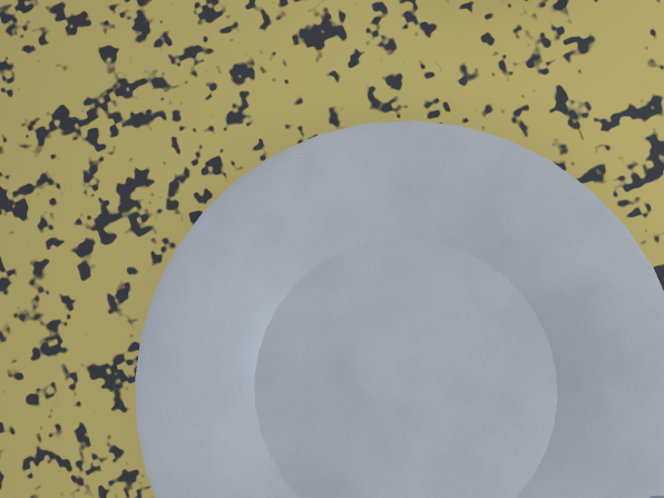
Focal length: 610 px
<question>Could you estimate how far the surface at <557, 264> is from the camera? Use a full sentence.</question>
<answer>The surface at <557, 264> sits 26.5 cm from the camera.</answer>
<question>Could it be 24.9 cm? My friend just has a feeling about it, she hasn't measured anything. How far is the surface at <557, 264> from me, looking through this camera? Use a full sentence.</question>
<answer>The camera sees the surface at <557, 264> at a depth of 26.5 cm.</answer>
